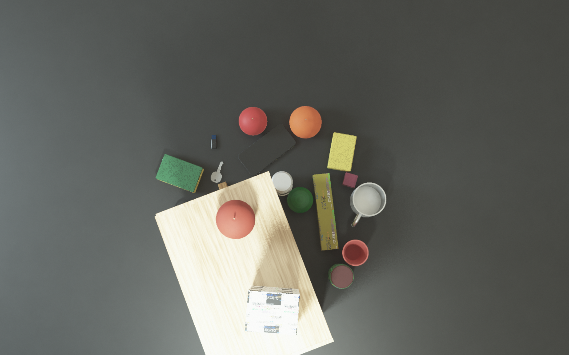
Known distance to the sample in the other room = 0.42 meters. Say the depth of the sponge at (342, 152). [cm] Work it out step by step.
Real size ≈ 9.4 cm
Opposite edges: (338, 170), (345, 134)
Apparent size = √((345 − 338)² + (170 − 134)²) = 37 px
Focal length ≈ 830 px
Depth = focal length × real size / apparent size = 830 × 9.4 / 37 = 210.9 cm
